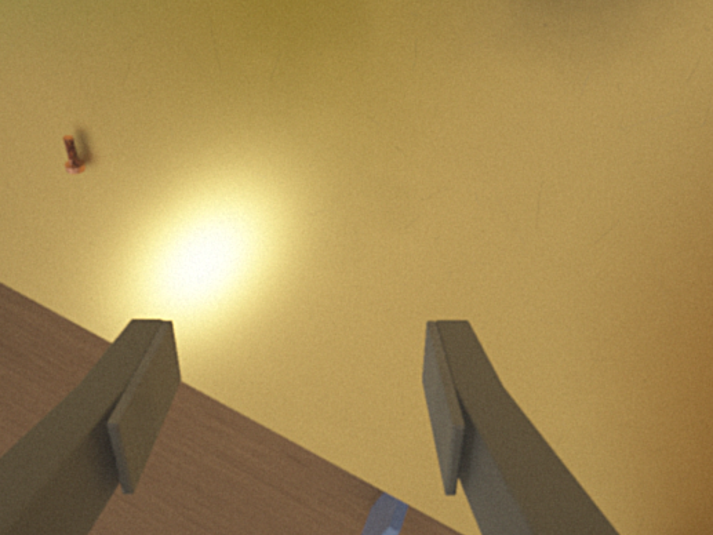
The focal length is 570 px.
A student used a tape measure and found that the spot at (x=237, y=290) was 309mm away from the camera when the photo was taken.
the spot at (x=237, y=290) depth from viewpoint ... 309mm
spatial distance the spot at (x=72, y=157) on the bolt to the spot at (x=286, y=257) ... 119mm
